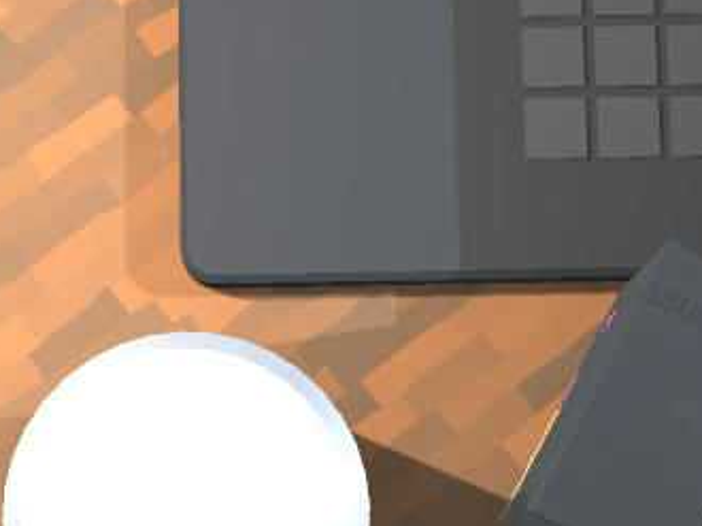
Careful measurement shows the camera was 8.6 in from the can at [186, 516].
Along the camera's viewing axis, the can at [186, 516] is 8.6 in out.
